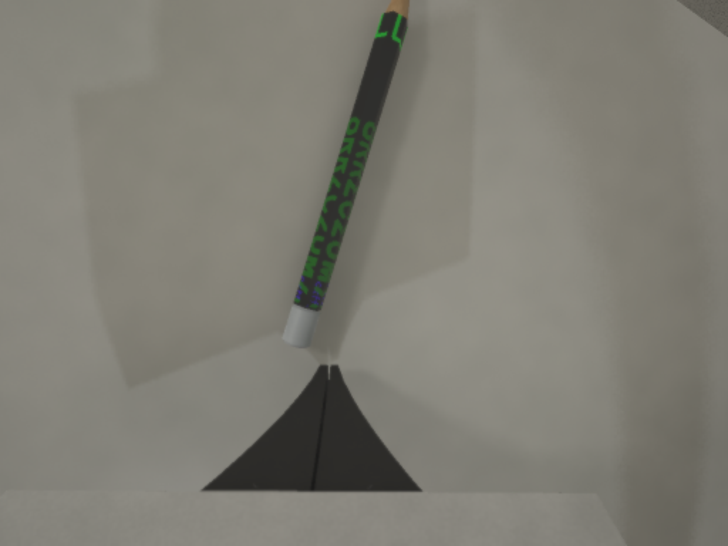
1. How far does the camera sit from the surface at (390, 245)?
approximately 16.5 centimetres
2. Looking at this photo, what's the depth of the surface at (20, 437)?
approximately 13 centimetres
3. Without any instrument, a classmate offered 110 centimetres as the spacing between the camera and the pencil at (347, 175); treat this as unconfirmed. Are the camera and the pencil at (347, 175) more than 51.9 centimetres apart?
no
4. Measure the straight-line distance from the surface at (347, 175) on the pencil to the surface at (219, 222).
approximately 4.9 centimetres
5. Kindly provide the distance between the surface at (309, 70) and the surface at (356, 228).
approximately 6 centimetres
